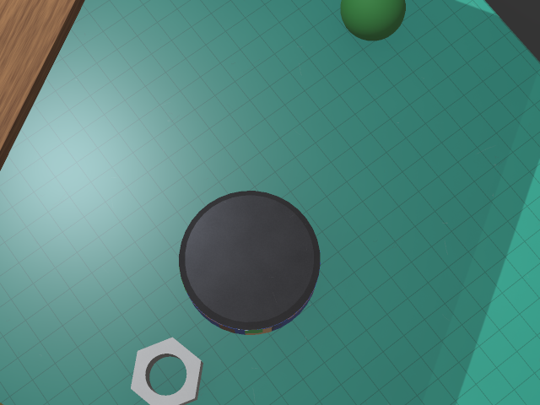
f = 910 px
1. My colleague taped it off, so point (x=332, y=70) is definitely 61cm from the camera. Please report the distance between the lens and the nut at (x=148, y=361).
Depth: 54.1cm.
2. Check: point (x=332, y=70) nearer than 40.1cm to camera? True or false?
false
